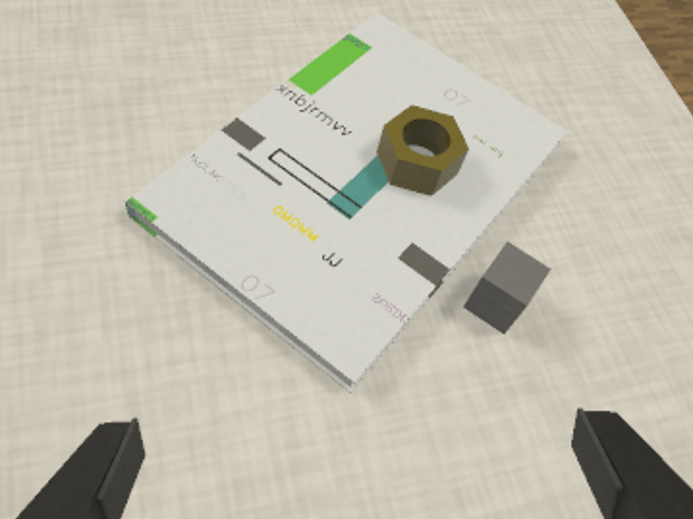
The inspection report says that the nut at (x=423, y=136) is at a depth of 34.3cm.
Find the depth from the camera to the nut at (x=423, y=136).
34.3cm
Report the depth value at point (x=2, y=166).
approx. 32.1cm
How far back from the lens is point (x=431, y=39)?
approx. 41.8cm
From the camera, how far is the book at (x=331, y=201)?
approx. 32.2cm
